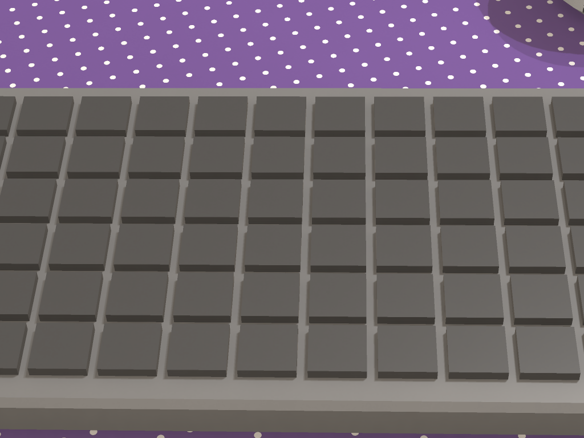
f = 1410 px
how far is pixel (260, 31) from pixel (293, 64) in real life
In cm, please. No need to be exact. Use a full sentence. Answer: Measured in 3D, the distance from pixel (293, 64) to pixel (260, 31) is 2 cm.
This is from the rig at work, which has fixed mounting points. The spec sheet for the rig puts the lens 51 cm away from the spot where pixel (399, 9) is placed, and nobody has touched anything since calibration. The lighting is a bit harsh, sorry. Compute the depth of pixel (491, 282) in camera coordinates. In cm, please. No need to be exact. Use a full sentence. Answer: The depth of pixel (491, 282) is 40 cm.
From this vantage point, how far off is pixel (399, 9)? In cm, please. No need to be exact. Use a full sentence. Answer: The camera depth at pixel (399, 9) is 51 cm.
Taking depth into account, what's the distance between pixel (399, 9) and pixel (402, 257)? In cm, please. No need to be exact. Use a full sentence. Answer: Pixel (399, 9) and pixel (402, 257) are 14 cm apart.
